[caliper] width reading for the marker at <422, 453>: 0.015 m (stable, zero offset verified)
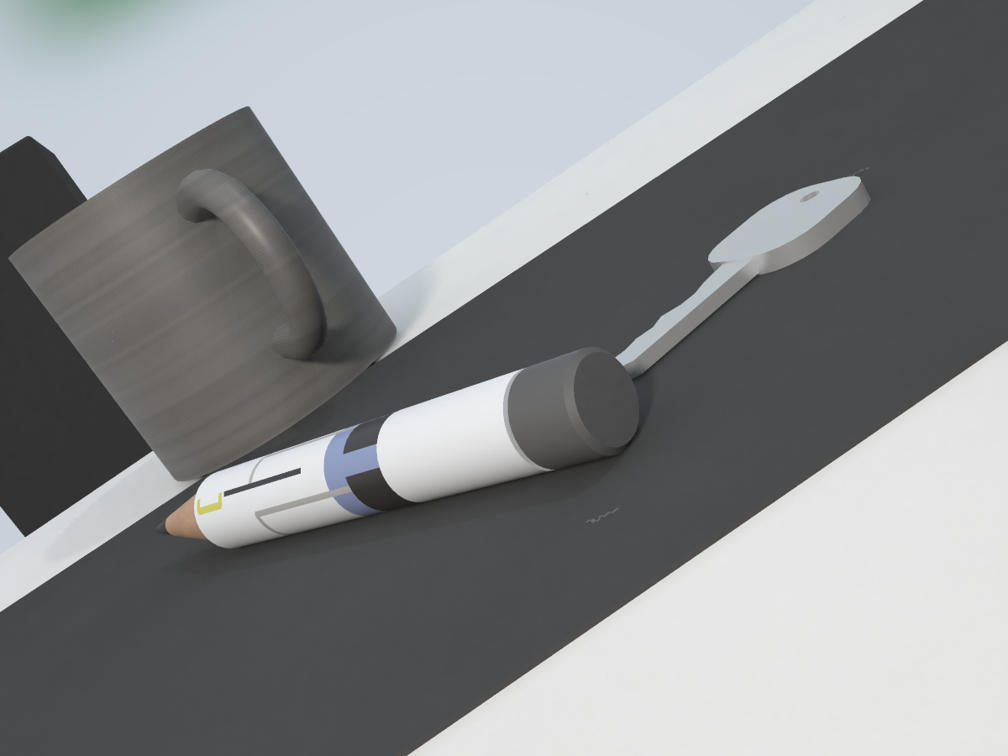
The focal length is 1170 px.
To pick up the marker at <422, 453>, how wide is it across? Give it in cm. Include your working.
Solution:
True size = 1.5 cm, as given
So the width is 1.5 cm.
